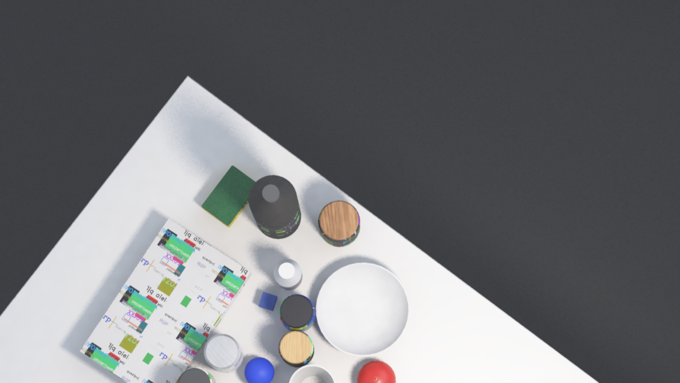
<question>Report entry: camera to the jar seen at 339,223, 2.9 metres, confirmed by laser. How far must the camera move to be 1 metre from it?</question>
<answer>1.9 metres.</answer>
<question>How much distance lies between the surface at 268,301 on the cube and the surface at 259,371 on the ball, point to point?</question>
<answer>0.11 metres.</answer>
